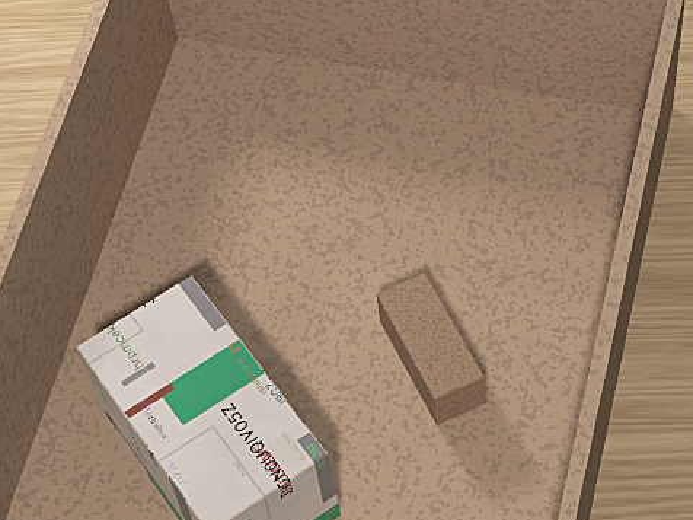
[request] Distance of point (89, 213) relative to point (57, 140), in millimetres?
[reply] 77 mm or so.
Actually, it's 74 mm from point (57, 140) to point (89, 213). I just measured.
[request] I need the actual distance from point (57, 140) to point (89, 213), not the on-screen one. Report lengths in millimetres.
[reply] Straight line: 74 mm.
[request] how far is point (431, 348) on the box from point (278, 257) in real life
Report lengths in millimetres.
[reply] 113 mm
